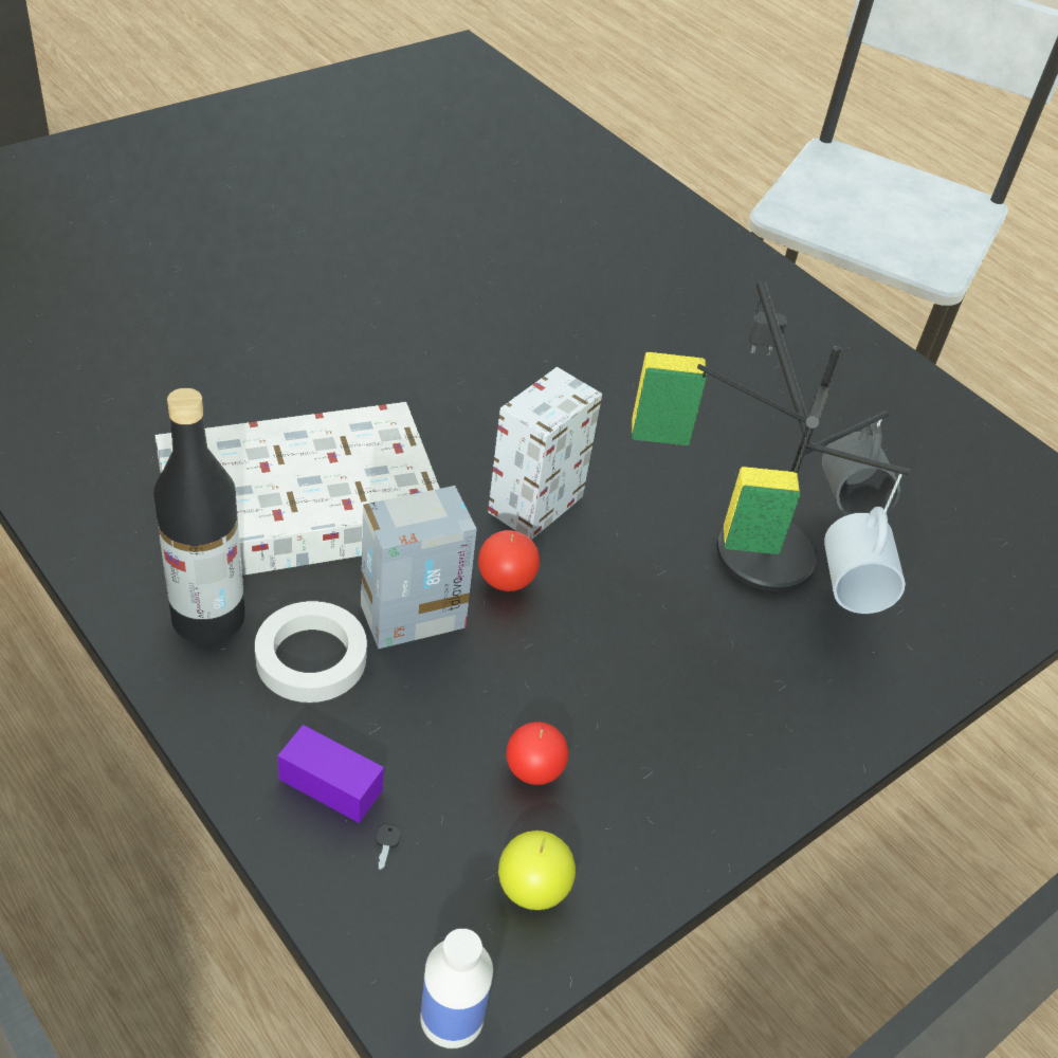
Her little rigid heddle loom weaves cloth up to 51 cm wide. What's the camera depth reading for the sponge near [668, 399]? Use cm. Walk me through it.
True span ≈ 6.6 cm
Edges: (637, 392), (698, 405)
Span in the image = √((698 - 637)² + (405 - 392)²) = 62 px
Focal length ≈ 1310 px
Distance = focal length × true span / span in the image = 1310 × 6.6 / 62 = 139.5 cm
